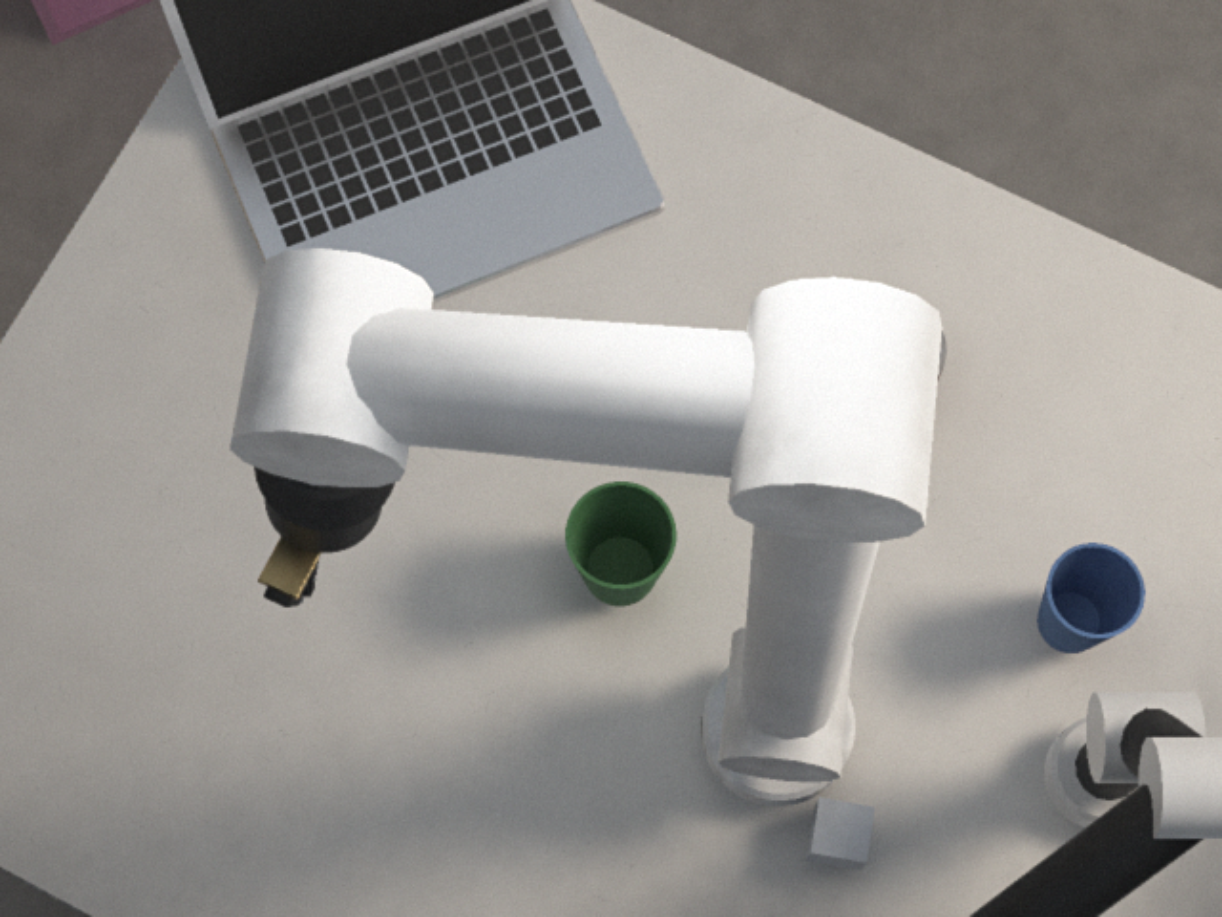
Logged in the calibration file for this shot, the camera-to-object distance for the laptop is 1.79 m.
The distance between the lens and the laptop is 1.79 m.
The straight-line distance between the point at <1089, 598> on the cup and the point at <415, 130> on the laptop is 0.63 m.
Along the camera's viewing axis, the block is 1.6 m out.
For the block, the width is 0.04 m.
